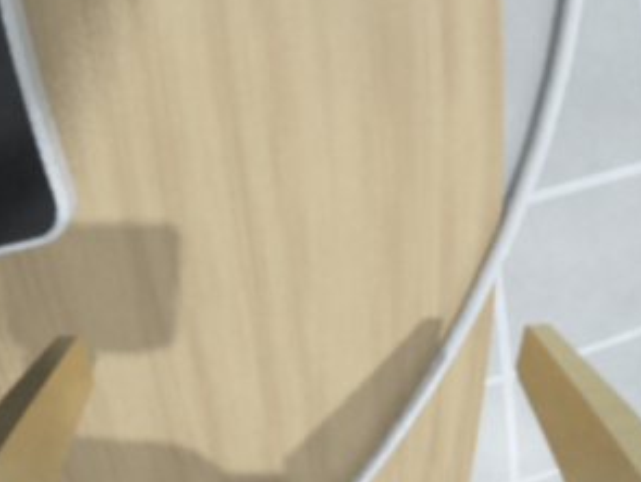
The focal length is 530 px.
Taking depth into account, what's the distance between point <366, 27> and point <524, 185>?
0.05 meters
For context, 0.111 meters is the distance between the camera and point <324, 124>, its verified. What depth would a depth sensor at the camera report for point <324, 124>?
0.111 meters
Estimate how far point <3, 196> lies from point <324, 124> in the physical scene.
0.076 meters
